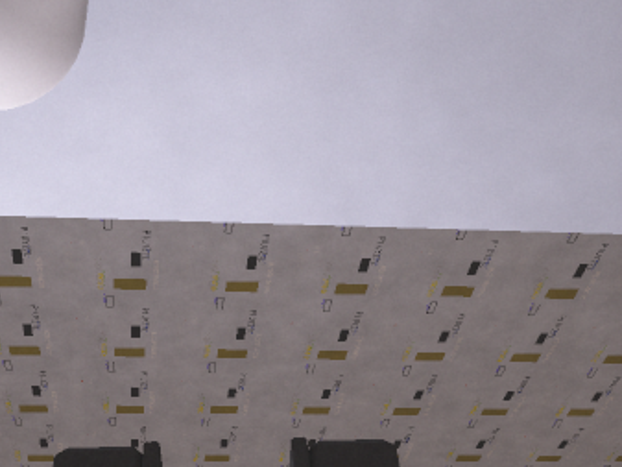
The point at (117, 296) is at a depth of 1538 mm.
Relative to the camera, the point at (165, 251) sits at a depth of 1467 mm.
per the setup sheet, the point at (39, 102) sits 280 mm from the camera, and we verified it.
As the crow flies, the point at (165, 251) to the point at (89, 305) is 195 mm.
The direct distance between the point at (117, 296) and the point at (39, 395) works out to 354 mm.
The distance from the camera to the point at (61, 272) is 1375 mm.
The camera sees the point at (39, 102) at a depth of 280 mm.
